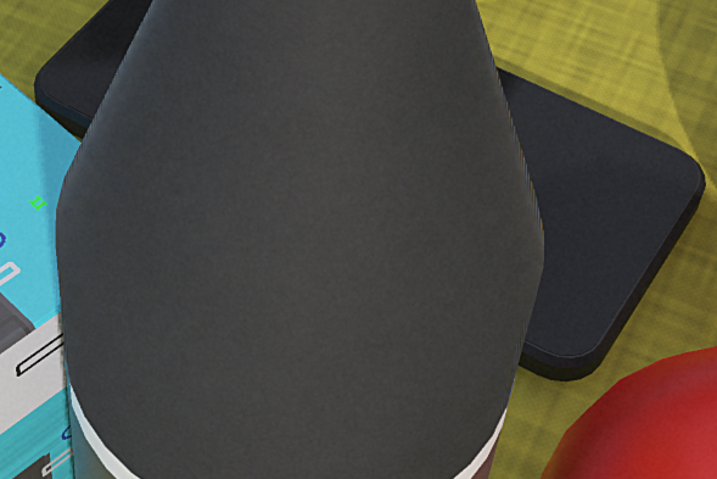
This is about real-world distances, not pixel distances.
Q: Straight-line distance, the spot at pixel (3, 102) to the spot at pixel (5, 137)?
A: 0.8 cm.
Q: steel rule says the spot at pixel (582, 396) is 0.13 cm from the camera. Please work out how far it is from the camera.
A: That 0.13 cm doesn't fit this picture. I'd estimate 36.7 cm.
